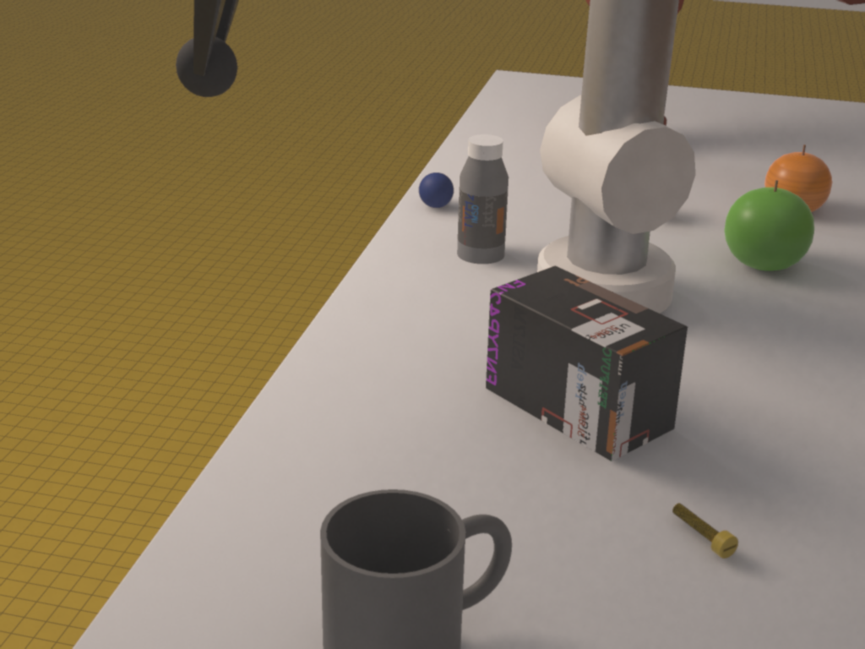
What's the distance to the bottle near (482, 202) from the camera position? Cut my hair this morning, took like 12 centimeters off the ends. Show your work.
Actual span ≈ 4.2 cm
Edge pixels: (458, 198), (506, 200)
Apparent span = √((506 − 458)² + (200 − 198)²) = 48 px
Focal length ≈ 1240 px
Depth = focal length × actual span / apparent span = 1240 × 4.2 / 48 = 108.5 cm
